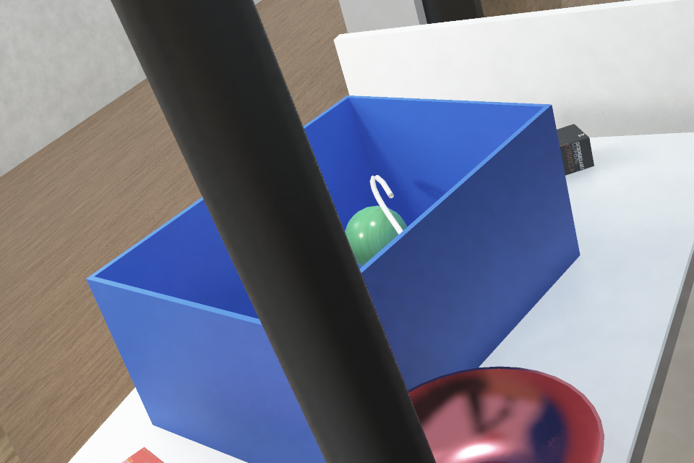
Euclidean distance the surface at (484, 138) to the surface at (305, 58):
379.9 centimetres
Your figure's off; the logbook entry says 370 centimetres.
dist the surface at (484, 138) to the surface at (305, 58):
370 centimetres
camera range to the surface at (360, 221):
100.3 centimetres
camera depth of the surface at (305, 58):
462.7 centimetres
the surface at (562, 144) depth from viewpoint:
115.4 centimetres
